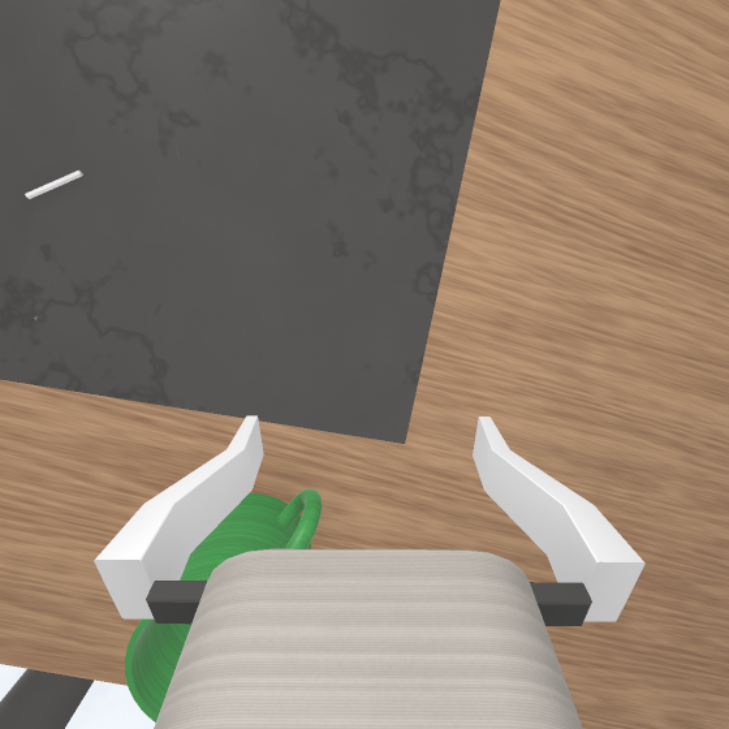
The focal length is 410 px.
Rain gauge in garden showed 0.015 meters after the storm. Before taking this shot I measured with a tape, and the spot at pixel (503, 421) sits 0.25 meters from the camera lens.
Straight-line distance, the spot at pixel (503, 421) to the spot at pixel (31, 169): 0.288 meters.
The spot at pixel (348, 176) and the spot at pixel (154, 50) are 0.111 meters apart.
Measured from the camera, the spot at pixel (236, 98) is 0.21 meters away.
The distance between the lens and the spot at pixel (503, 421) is 0.25 meters.
